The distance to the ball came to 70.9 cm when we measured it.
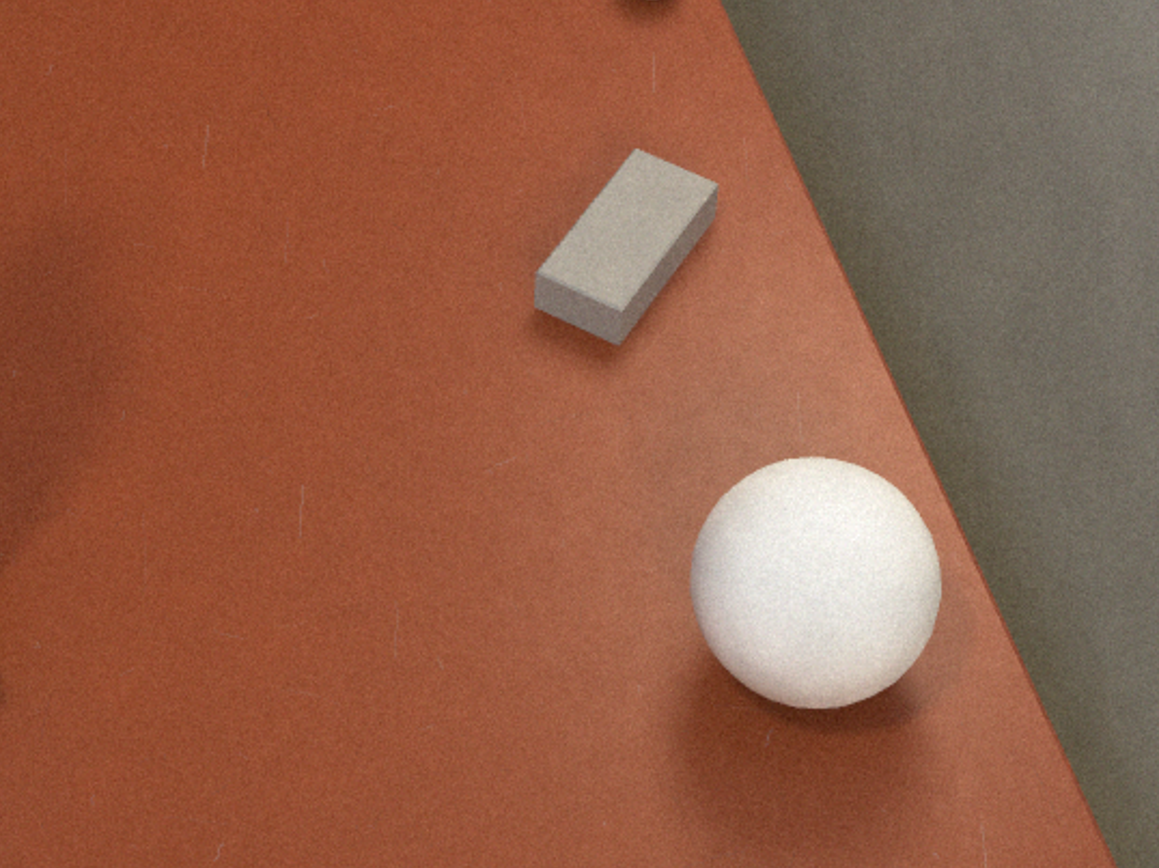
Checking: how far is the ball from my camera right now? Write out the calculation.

Depth ~ 70.9 cm (from the question)
Answer: 70.9 cm
